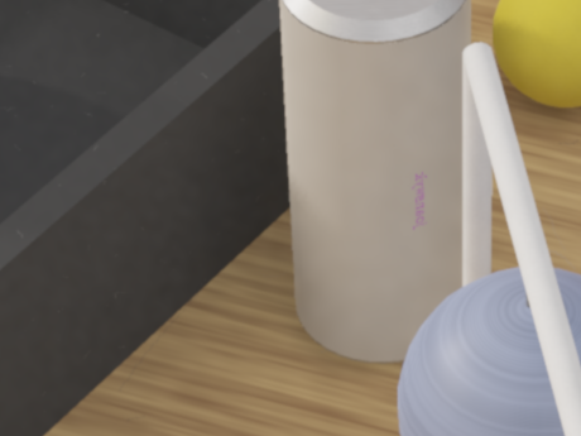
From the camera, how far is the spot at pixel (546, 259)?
Relative to the camera, the spot at pixel (546, 259) sits at a depth of 0.718 m.
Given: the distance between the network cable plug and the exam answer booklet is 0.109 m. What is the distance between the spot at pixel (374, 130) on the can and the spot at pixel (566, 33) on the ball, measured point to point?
The 3D distance between the spot at pixel (374, 130) on the can and the spot at pixel (566, 33) on the ball comes to 0.137 m.
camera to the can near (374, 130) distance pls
The camera sees the can near (374, 130) at a depth of 0.865 m.
